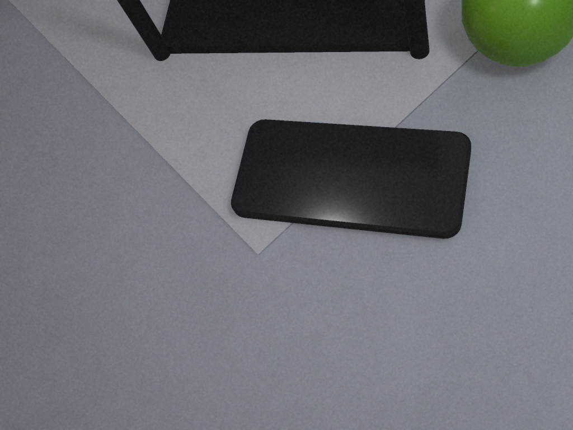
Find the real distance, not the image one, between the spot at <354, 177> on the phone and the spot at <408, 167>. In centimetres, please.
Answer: About 3.6 cm
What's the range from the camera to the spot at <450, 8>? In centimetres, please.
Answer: About 54.9 cm
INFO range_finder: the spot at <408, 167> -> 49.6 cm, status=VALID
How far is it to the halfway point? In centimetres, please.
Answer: 24.8 cm
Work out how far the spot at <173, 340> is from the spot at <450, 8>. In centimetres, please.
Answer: About 30.9 cm
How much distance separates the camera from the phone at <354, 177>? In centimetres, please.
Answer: About 50.2 cm
